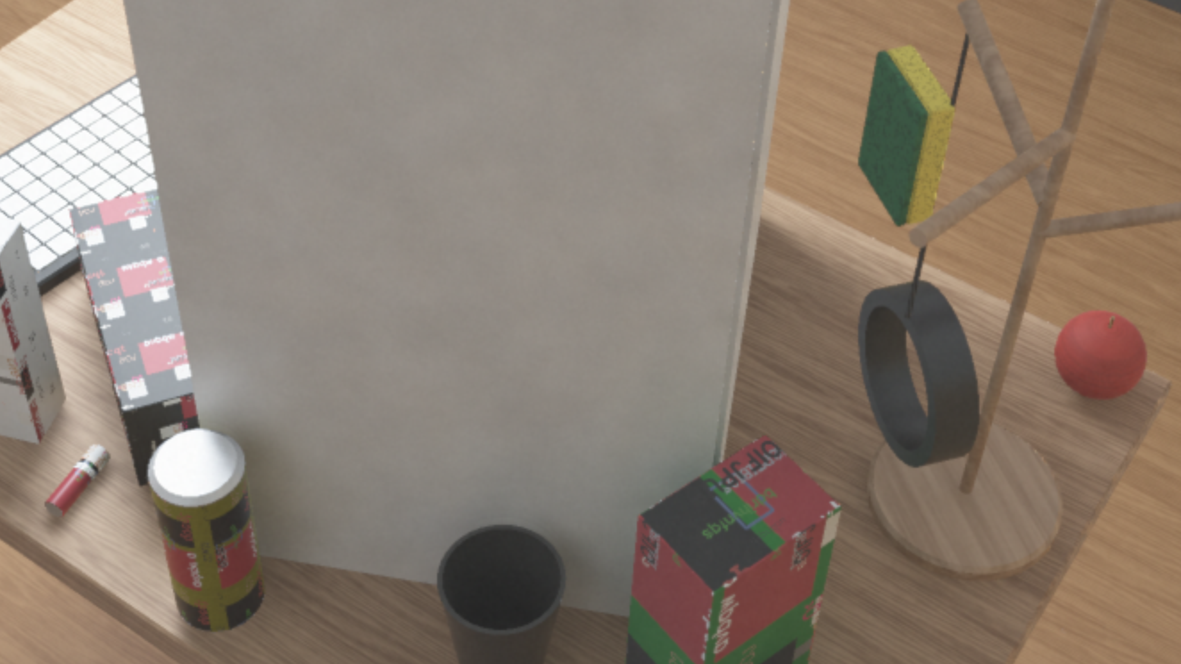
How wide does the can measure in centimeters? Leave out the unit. 5.1
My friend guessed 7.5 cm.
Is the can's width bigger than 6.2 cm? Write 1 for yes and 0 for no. 0
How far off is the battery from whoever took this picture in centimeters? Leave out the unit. 115.3
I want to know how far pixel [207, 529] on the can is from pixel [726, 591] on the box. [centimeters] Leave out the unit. 29.6
